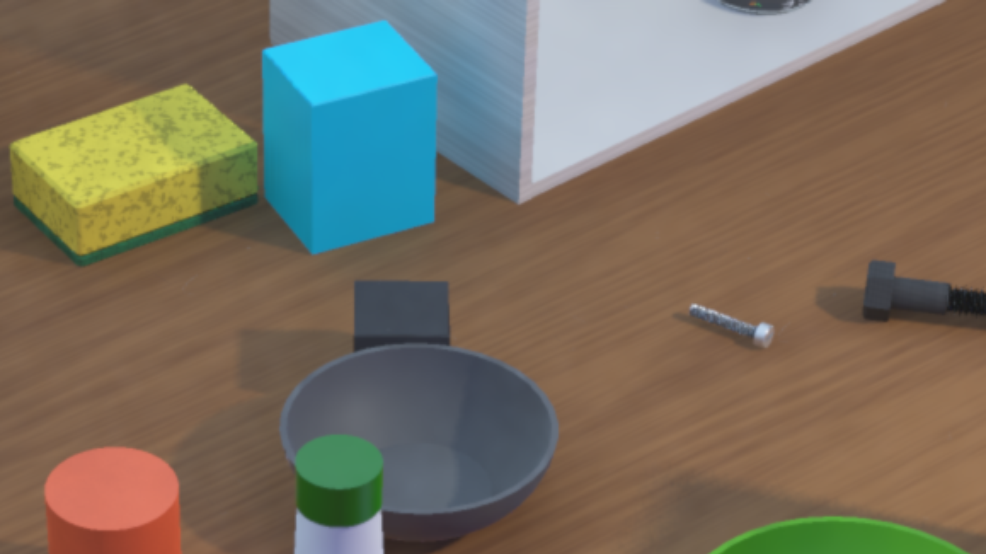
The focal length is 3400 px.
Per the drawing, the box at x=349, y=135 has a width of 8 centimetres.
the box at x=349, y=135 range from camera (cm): 154
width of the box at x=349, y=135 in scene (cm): 8
